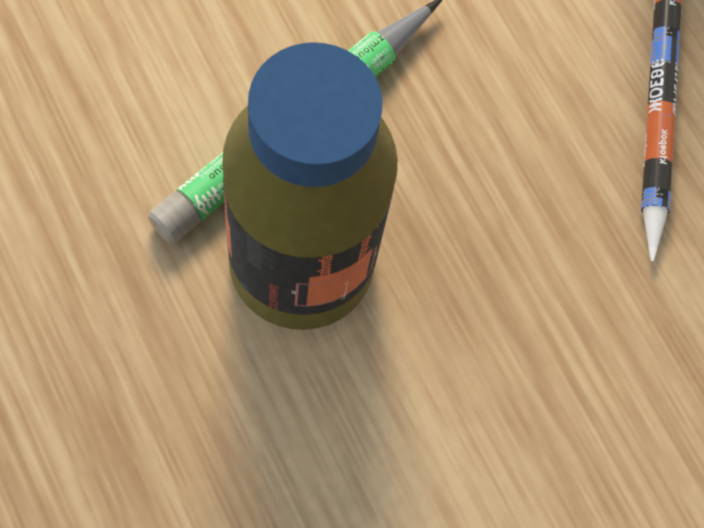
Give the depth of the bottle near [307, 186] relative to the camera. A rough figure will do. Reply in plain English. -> 30 cm or so.
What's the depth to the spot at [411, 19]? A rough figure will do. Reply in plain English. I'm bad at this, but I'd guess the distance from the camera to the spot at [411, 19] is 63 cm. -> I'd say 41 cm.
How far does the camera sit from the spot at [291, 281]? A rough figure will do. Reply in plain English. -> Somewhere near 35 cm.
